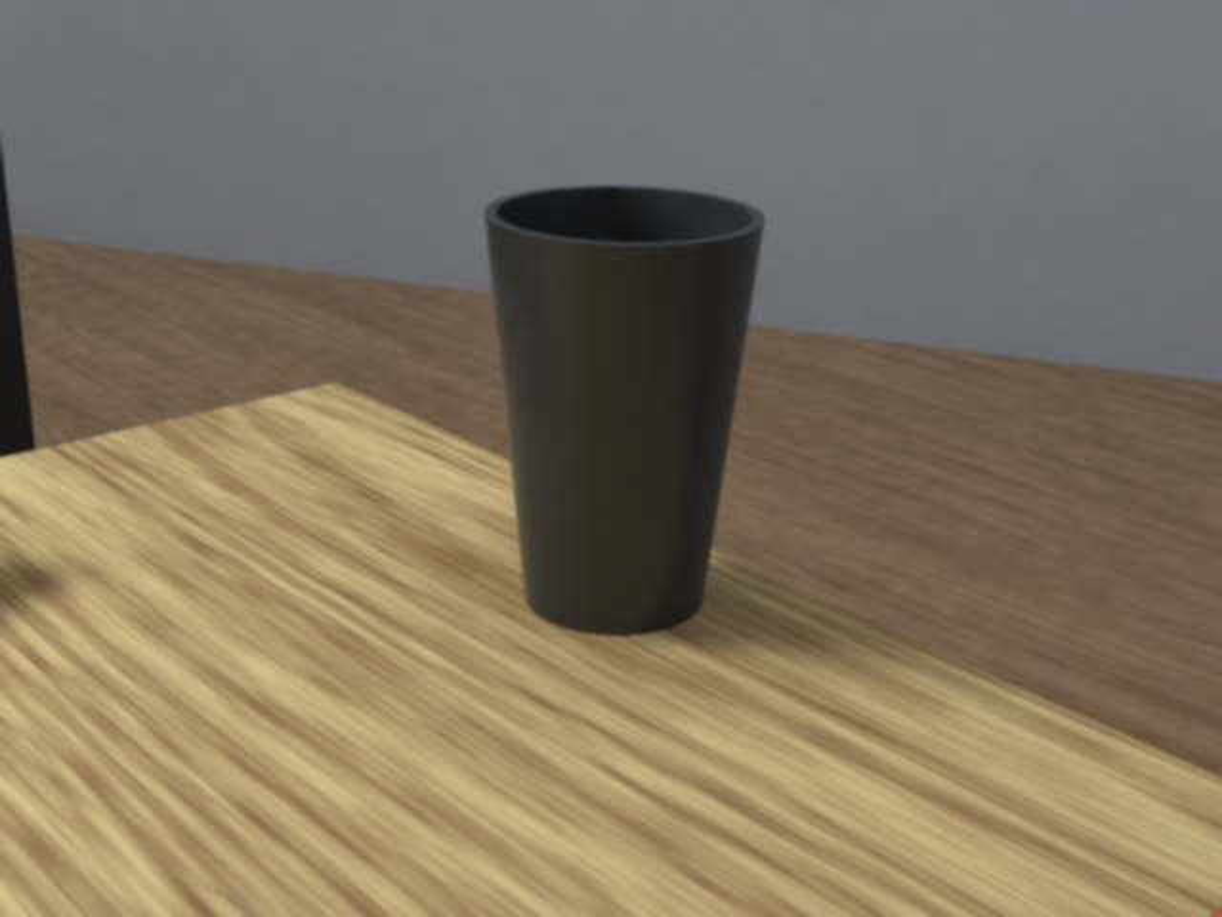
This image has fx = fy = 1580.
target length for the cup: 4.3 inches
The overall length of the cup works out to 4.9 inches.
